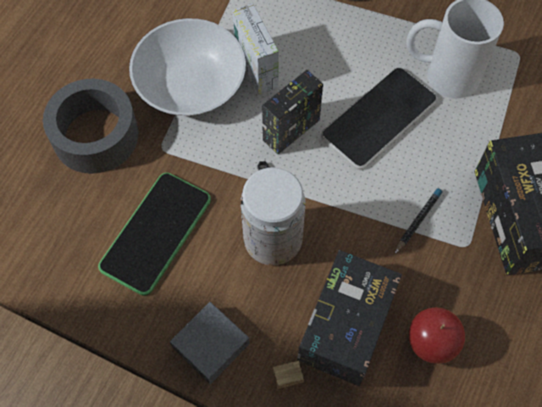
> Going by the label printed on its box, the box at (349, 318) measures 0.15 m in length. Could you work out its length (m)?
0.15
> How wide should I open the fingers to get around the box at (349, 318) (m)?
0.085
